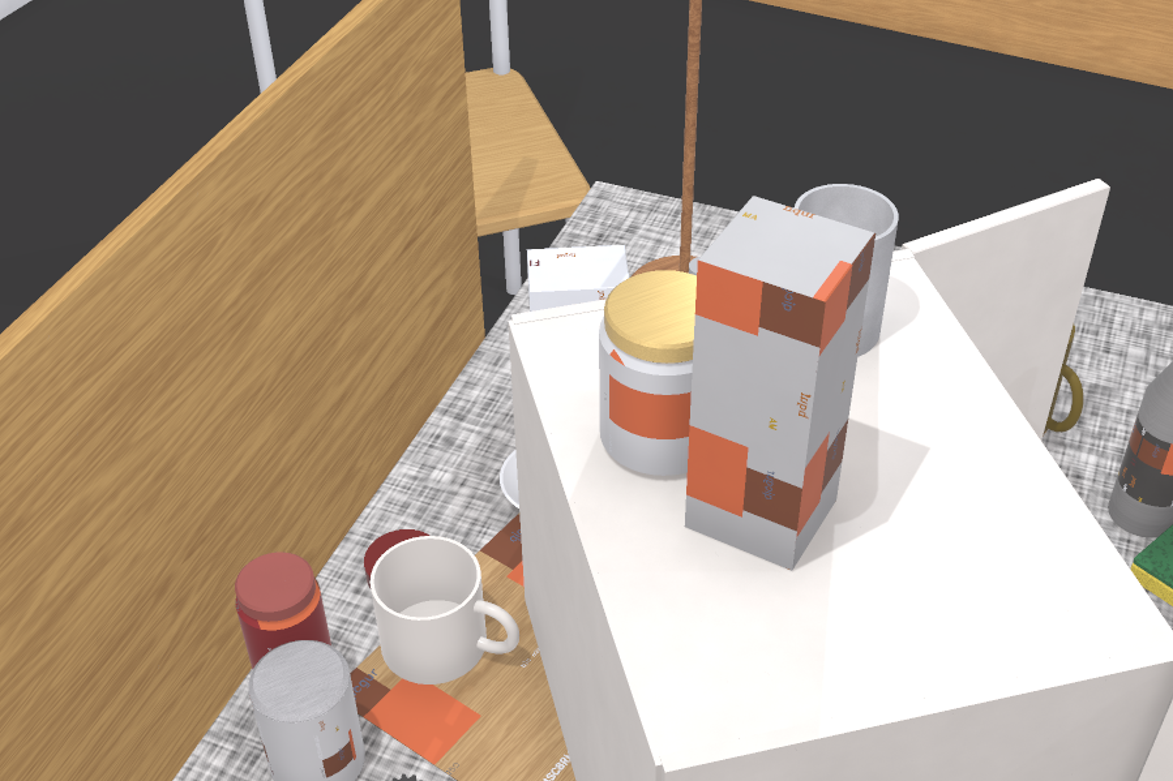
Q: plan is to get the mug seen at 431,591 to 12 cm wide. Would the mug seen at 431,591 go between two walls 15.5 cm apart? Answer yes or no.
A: yes
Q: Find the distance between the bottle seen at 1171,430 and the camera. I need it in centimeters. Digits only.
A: 122.6
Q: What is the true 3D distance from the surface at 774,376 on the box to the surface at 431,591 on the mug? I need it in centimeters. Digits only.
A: 55
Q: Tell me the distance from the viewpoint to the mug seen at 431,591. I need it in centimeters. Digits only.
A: 125.8
